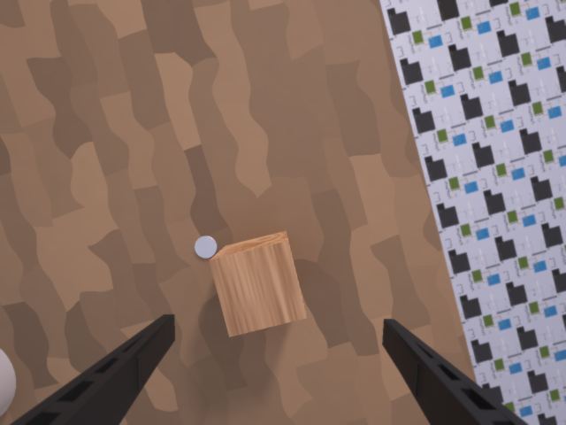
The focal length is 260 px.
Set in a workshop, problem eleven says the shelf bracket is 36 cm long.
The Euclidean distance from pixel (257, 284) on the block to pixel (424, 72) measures 124 cm.
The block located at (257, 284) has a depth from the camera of 19 cm.
